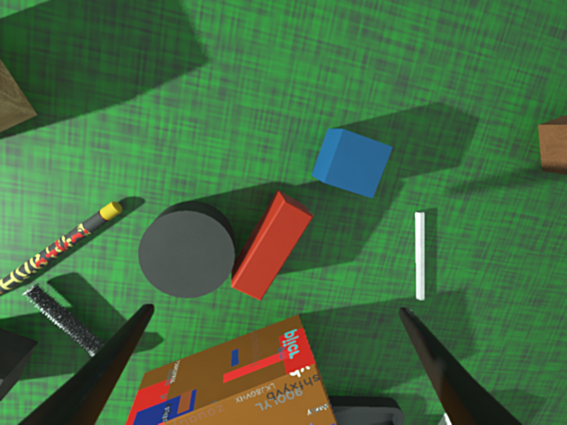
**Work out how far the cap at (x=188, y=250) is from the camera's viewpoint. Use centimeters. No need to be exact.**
18cm

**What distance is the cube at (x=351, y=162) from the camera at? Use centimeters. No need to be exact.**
17cm

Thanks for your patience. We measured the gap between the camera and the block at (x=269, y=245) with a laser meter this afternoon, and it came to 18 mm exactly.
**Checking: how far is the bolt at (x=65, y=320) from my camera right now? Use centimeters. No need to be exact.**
19cm

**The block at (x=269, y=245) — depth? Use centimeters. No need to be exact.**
That 18 mm doesn't fit this picture. I'd estimate 18cm.

